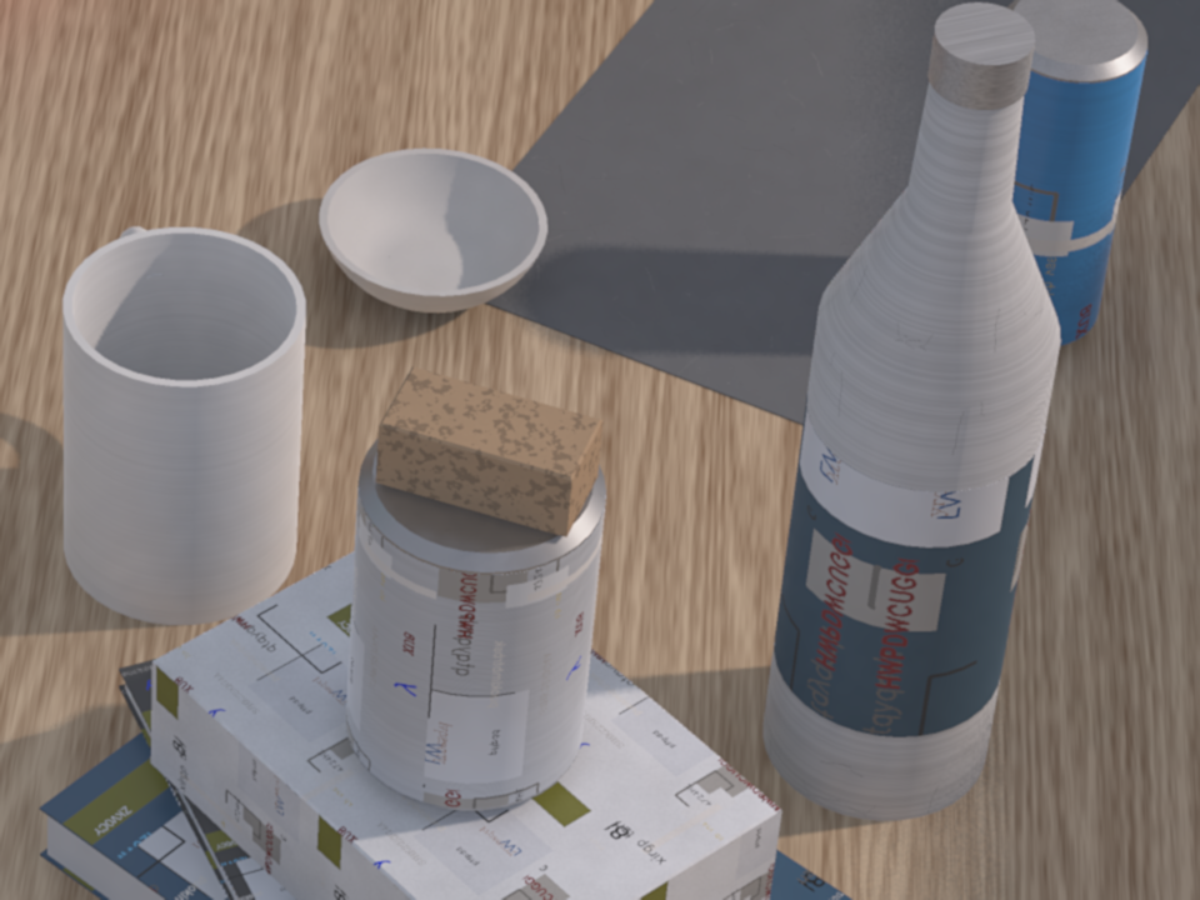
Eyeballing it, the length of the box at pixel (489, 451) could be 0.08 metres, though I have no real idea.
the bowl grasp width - 0.08 metres
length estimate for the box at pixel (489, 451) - 0.07 metres
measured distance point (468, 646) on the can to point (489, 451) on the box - 0.06 metres
